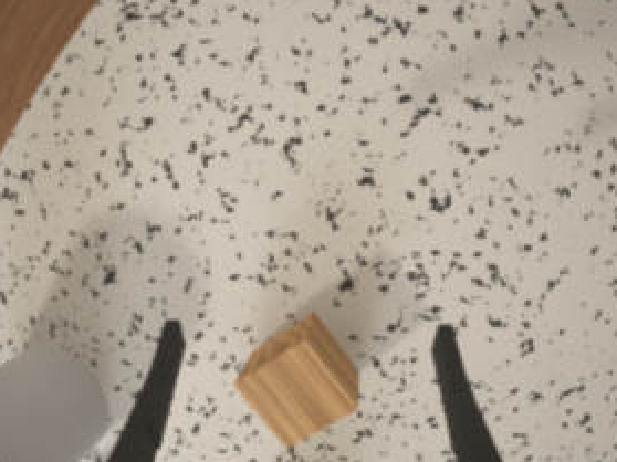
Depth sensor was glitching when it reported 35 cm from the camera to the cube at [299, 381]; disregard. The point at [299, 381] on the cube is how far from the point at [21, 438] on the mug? approx 14 cm
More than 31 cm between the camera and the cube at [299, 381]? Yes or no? No.
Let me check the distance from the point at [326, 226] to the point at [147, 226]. My estimate is 10 cm.
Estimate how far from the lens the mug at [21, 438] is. Roughly 19 cm from the viewpoint.
